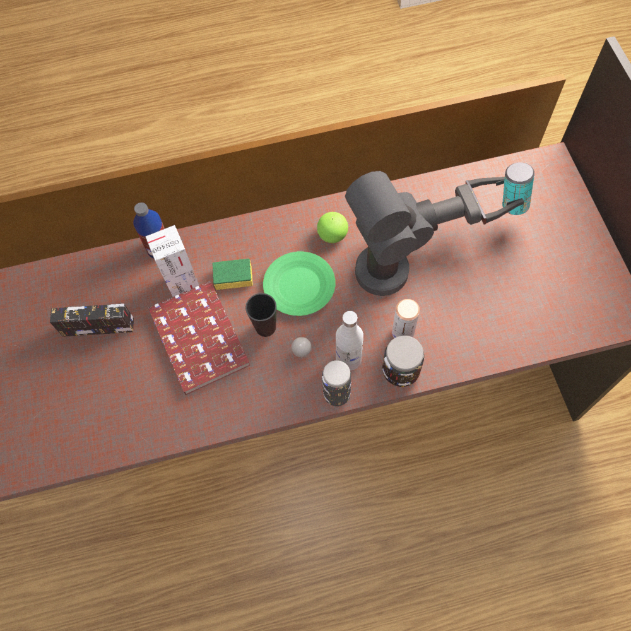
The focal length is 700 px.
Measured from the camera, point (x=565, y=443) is 2.2 metres away.
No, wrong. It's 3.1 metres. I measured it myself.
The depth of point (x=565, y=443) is 3.1 metres.
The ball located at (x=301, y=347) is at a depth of 2.2 metres.
